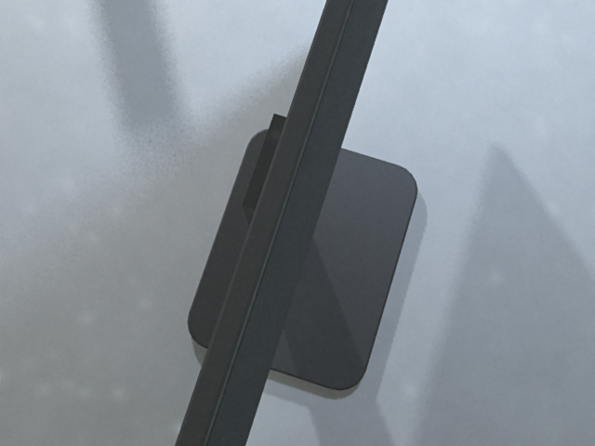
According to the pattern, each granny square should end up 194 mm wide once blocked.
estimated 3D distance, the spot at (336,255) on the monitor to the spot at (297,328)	76 mm
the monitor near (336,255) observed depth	635 mm
